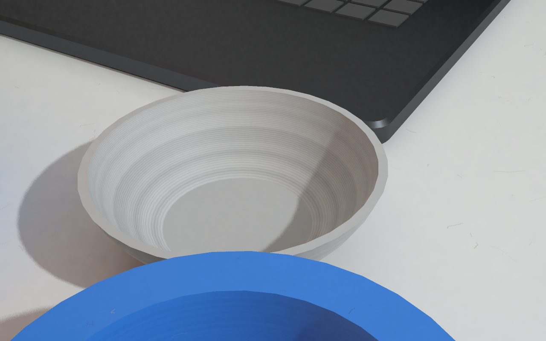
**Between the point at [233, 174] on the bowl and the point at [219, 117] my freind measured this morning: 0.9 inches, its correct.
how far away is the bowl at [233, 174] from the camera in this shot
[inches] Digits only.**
10.1

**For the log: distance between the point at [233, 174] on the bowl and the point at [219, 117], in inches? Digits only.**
0.9

